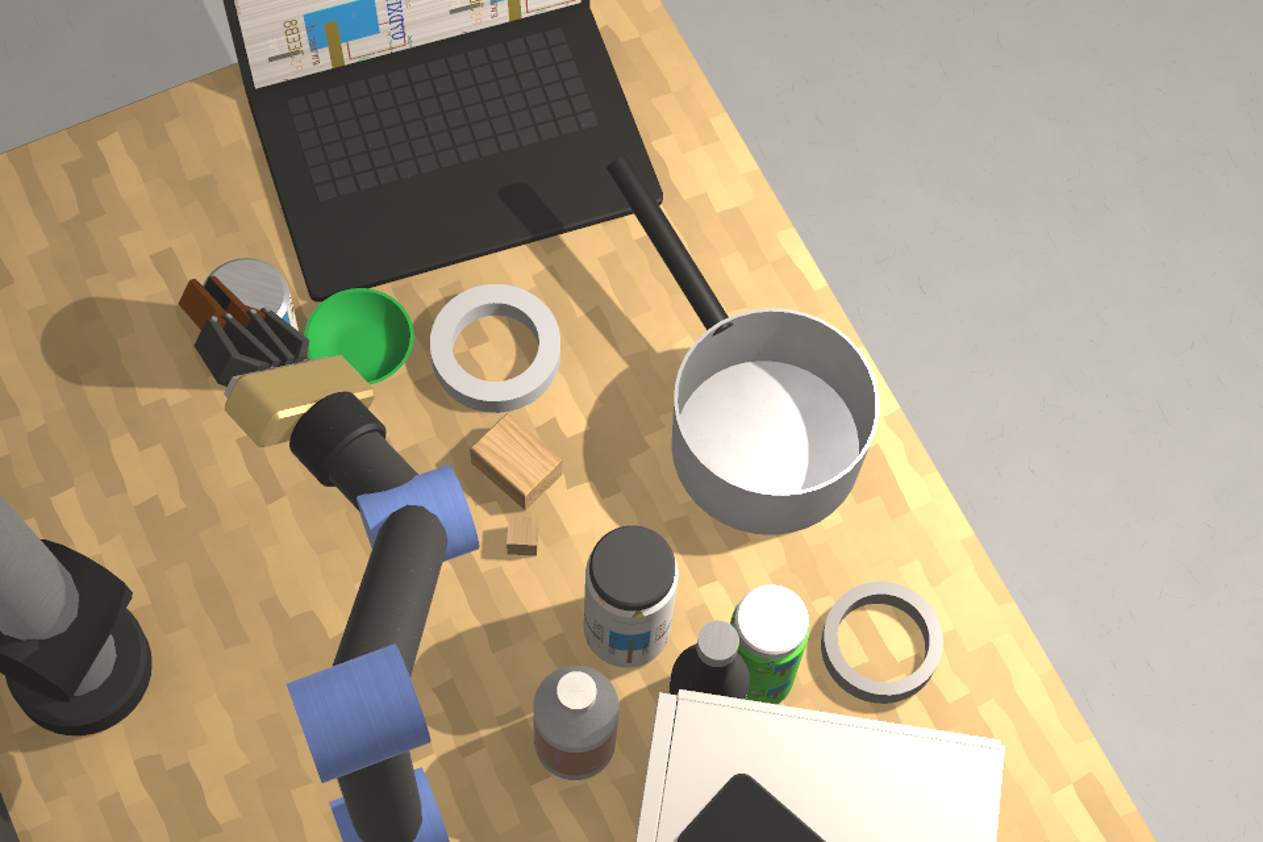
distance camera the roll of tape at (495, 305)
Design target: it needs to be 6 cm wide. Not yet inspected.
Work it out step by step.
True size ≈ 11.1 cm
Edges: (430, 348), (559, 348)
Size in the image = 559 − 430 = 129 px
Focal length ≈ 2240 px
Depth = focal length × true size / size in the image = 2240 × 11.1 / 129 = 192.7 cm
